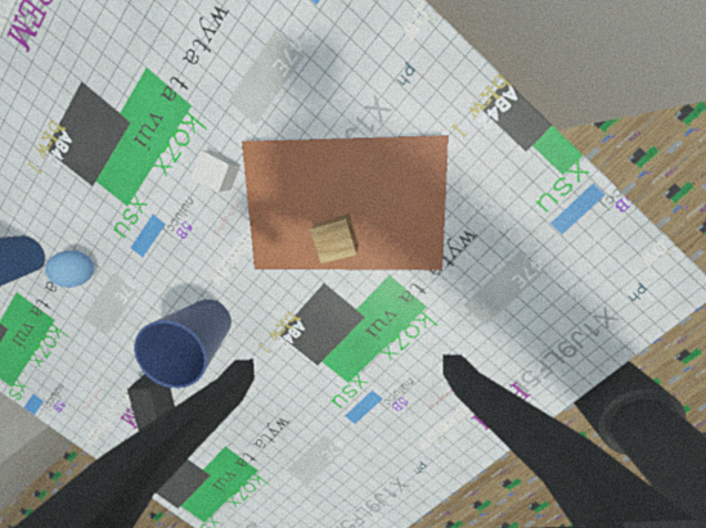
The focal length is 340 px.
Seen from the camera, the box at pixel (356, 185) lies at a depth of 323 millimeters.
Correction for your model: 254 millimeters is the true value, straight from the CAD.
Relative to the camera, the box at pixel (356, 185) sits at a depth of 254 millimeters.
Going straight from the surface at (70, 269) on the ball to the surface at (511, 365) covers 398 millimeters.
